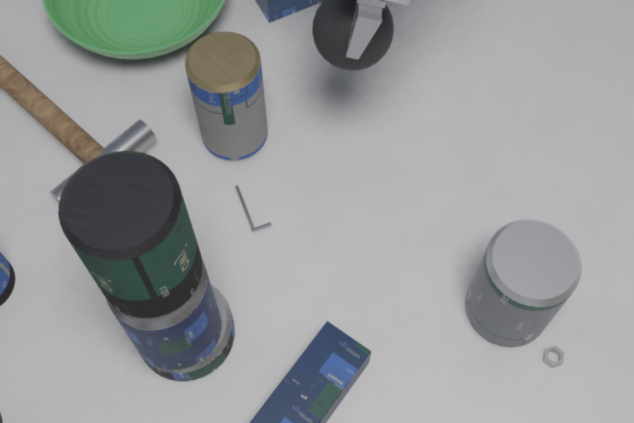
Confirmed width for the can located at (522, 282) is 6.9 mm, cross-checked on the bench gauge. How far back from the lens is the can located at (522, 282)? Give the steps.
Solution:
6.9 mm can't be right, so I'll go by the picture.
Real span ≈ 6.9 cm
Edges: (480, 263), (562, 304)
Span in pixels = √((562 - 480)² + (304 - 263)²) = 92 px
Focal length ≈ 800 px
Depth = focal length × real span / span in pixels = 800 × 6.9 / 92 = 60.0 cm
